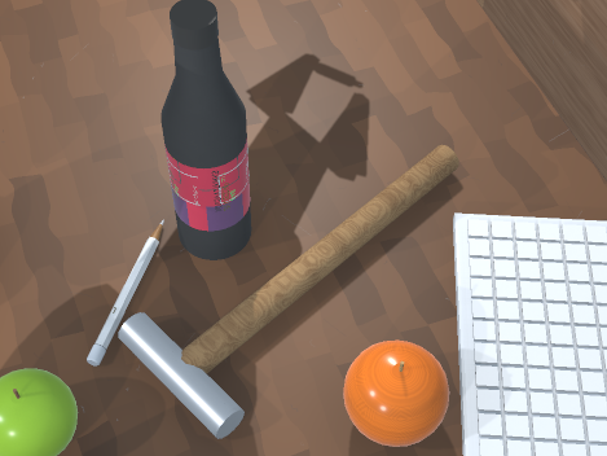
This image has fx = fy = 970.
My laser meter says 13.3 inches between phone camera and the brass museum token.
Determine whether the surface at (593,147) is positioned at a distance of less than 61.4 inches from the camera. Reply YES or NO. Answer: YES
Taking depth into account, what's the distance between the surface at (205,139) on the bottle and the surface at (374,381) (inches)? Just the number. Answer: 7.9
